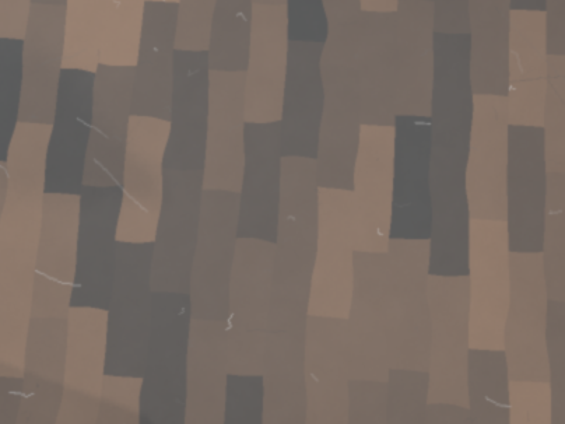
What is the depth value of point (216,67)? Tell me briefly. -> The camera is separated from point (216,67) by 272 mm.
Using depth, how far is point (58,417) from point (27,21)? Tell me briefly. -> Straight-line distance, point (58,417) to point (27,21): 153 mm.
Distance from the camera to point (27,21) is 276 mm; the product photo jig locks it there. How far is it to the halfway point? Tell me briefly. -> It works out to 138 mm.
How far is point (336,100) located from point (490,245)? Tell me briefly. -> In the real scene, point (336,100) and point (490,245) are separated by 81 mm, point to point.
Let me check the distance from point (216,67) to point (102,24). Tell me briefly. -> Measured in 3D, the distance from point (216,67) to point (102,24) is 48 mm.
